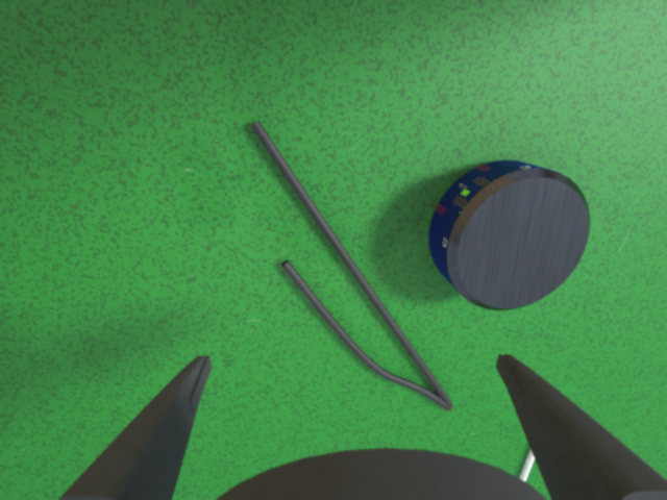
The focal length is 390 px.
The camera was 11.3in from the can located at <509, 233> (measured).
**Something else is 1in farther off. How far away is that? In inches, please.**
12.3in

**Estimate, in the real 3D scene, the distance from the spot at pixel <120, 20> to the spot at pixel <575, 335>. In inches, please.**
approximately 18.6in

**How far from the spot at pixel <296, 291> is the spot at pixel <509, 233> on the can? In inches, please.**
approximately 6.8in

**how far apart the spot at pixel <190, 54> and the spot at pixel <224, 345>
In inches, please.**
approximately 9in

